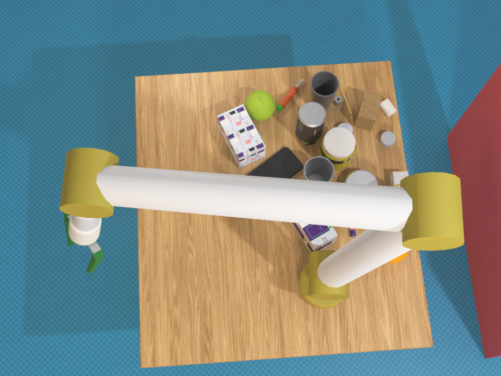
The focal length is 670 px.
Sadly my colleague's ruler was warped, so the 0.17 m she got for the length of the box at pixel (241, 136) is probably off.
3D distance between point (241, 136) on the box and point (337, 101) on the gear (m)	0.28
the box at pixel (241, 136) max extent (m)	0.14
